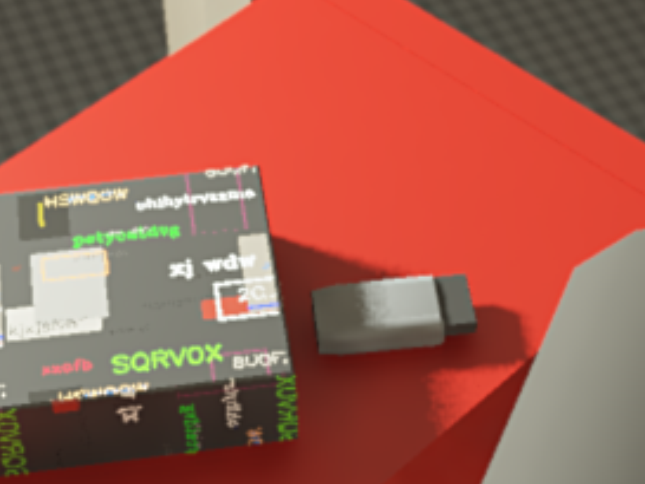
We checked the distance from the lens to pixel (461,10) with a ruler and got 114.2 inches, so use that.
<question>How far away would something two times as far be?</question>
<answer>228.4 inches</answer>
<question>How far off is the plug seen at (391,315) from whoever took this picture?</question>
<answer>Approx. 23.4 inches</answer>
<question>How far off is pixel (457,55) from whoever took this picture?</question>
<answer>Approx. 26.8 inches</answer>
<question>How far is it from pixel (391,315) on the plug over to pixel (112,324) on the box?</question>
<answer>Approx. 3 inches</answer>
